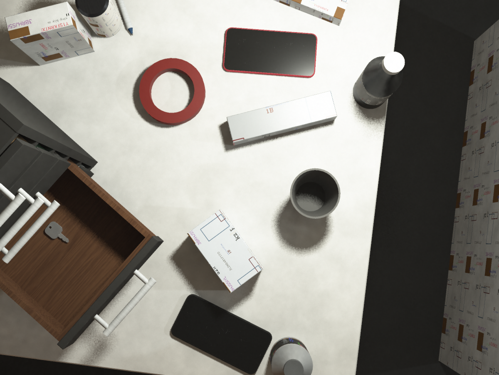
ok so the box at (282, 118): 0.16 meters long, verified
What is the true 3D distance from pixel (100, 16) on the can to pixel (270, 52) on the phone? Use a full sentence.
A string stretched from pixel (100, 16) on the can to pixel (270, 52) on the phone would measure 0.26 meters.

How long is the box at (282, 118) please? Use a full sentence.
The longest visible dimension of the box at (282, 118) is 0.16 meters.

